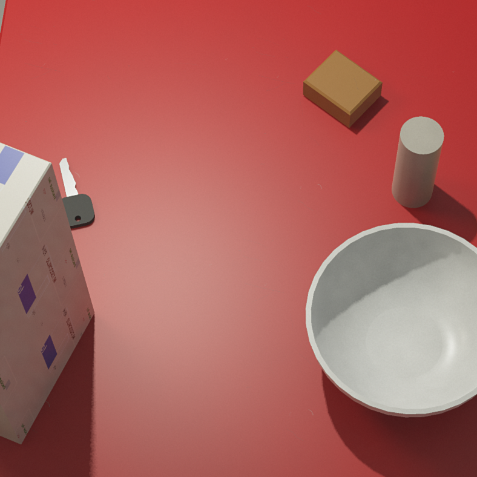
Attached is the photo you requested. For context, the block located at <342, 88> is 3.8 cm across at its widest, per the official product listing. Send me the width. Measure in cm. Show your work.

Physical size ~ 3.8 cm (as stated)
No estimate is needed, so the answer is 3.8 cm.
